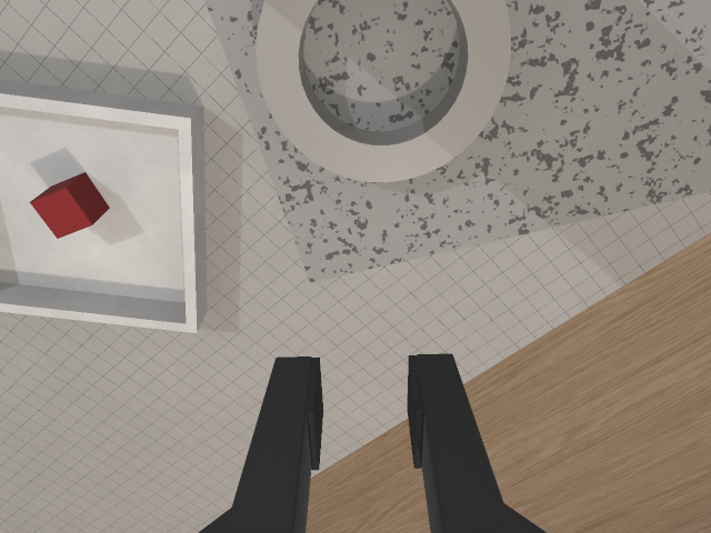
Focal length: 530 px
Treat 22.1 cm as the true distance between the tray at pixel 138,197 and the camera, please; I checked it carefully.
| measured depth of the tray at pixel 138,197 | 22.1 cm |
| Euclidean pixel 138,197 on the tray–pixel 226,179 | 3.8 cm |
